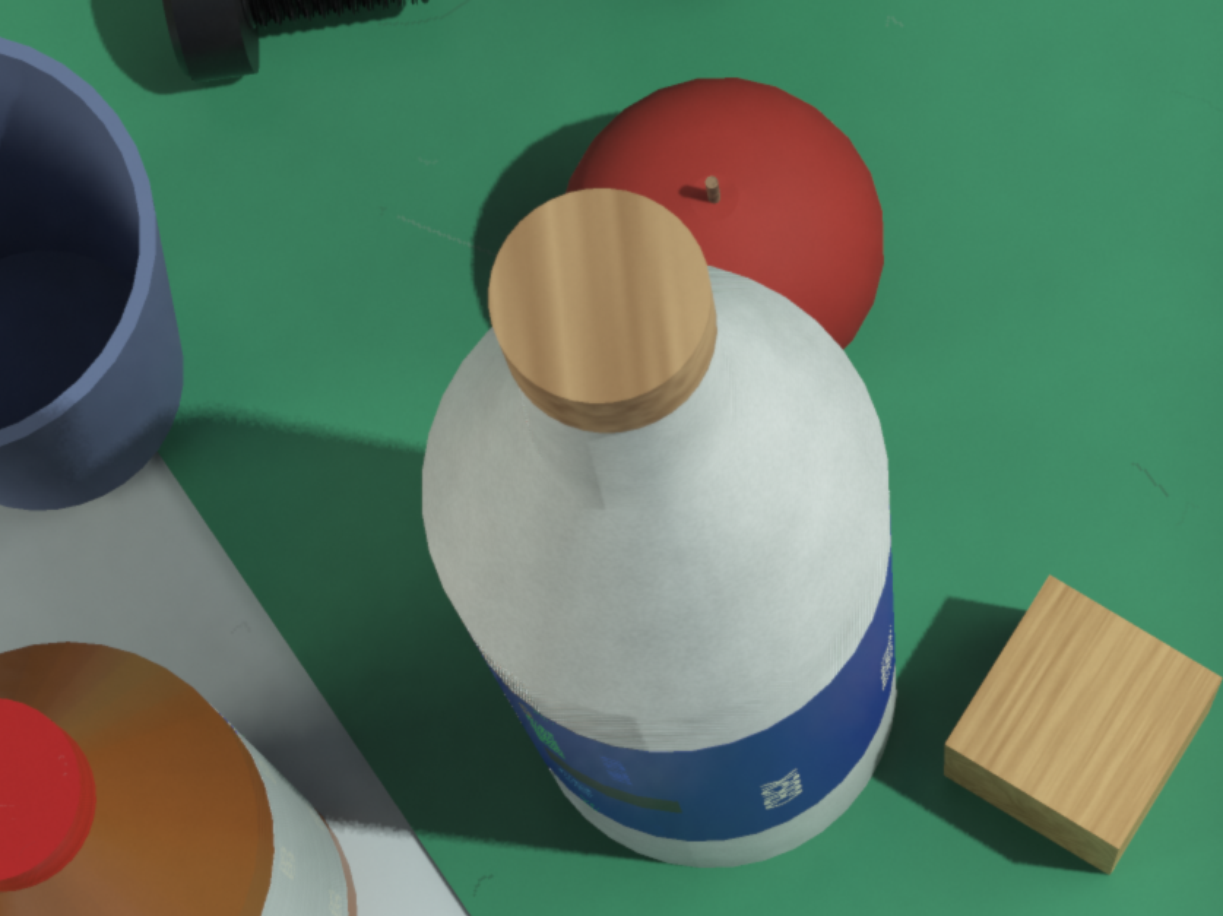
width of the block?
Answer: It's about 0.04 meters across.
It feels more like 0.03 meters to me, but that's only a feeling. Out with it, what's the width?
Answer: Probably around 0.04 meters.
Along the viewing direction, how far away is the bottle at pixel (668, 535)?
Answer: It's 0.61 meters away.
